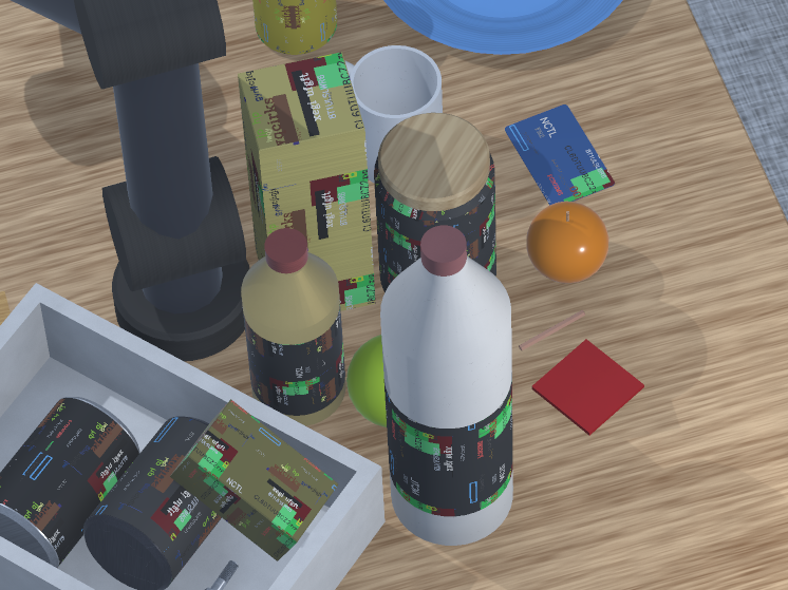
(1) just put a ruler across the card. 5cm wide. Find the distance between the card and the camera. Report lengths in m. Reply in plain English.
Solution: The camera is 2.75 m from the card.
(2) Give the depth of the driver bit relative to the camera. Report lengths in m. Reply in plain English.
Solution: The camera is 2.66 m from the driver bit.
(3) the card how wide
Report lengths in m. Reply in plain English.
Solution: 0.05 m wide.
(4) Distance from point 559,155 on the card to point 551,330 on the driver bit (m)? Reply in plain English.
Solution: I get 0.15 m.
